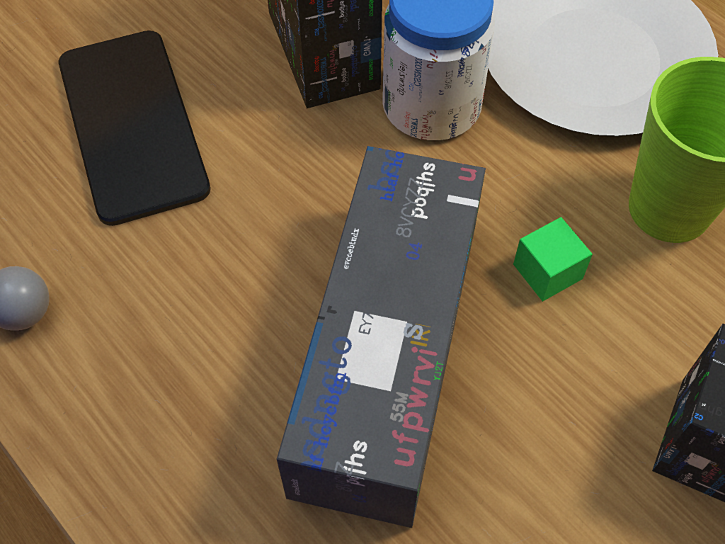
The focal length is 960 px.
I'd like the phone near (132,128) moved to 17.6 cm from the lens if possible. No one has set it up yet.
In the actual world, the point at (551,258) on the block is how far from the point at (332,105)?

20.6 cm.

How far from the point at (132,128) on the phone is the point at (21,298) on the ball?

15.9 cm.

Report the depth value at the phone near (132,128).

67.4 cm.

